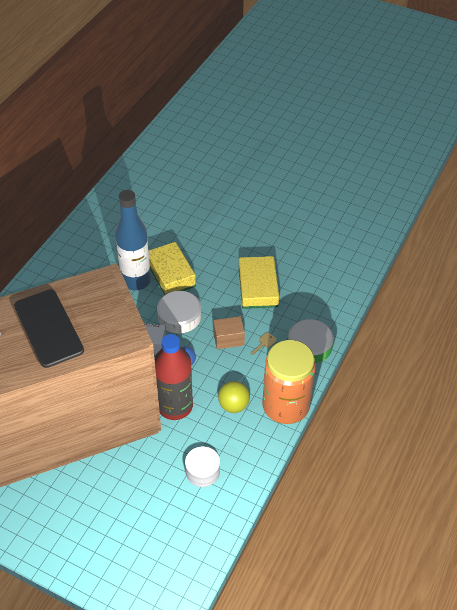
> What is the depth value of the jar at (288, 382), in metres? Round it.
1.5 m.
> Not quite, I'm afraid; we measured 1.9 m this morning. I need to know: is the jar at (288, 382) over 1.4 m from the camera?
Yes.
